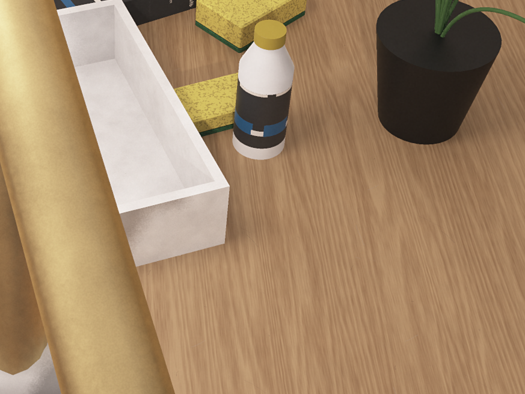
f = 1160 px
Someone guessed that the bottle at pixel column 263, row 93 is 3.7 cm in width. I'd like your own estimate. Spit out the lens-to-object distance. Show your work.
Real size ≈ 5.1 cm
Edge pixels: (237, 86), (290, 92)
Apparent size = √((290 − 237)² + (92 − 86)²) = 53 px
Depth = focal length × real size ÷ apparent size = 1160 × 5.1 ÷ 53 = 111.6 cm
